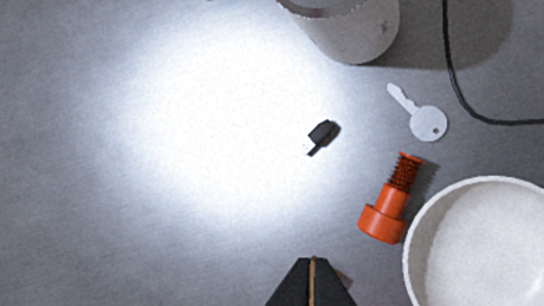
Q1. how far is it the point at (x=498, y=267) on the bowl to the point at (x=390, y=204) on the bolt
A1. roughly 84 millimeters

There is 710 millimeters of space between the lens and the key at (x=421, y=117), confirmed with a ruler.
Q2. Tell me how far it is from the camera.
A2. That's 710 millimeters.

